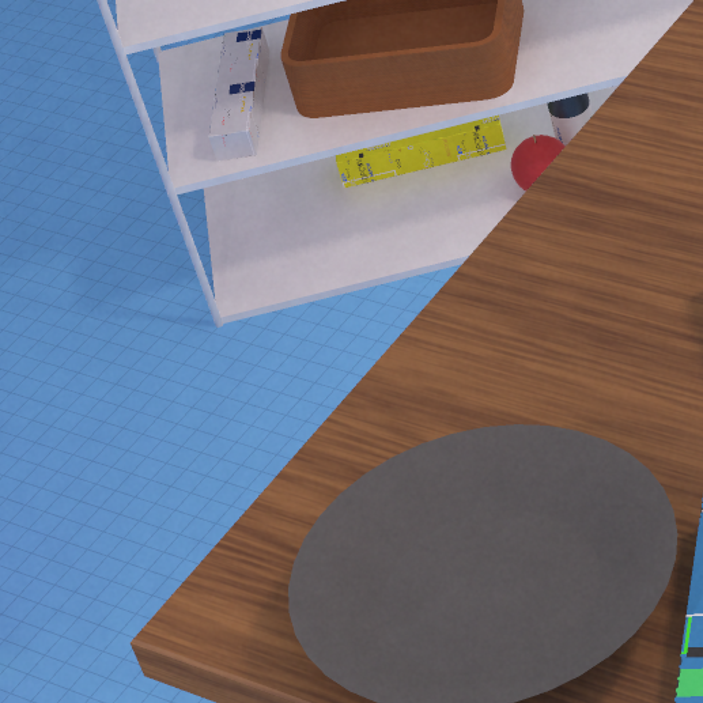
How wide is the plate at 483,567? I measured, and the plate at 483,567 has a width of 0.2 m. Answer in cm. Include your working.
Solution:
True span = 20.0 cm (your figure)
No estimate is needed, so the answer is 20.0 cm.
